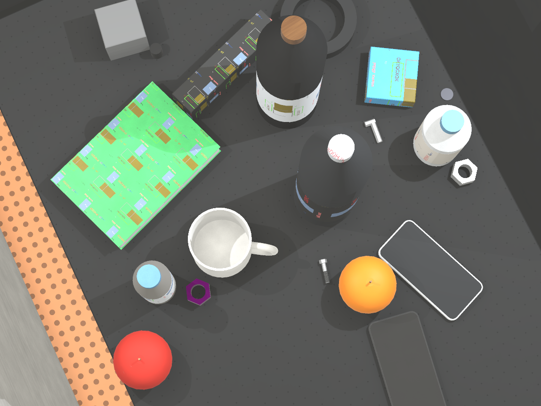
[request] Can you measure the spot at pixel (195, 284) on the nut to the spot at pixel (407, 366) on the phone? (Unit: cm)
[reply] Approximately 31 cm.
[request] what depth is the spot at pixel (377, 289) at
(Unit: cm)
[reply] Approximately 144 cm.
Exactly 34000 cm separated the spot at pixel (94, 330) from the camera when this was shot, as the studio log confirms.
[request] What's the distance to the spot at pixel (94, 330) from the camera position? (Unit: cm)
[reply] Roughly 230 cm. The 34000 cm figure must have the wrong number or unit.
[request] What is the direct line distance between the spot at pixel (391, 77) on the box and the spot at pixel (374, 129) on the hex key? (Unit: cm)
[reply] Approximately 8 cm.
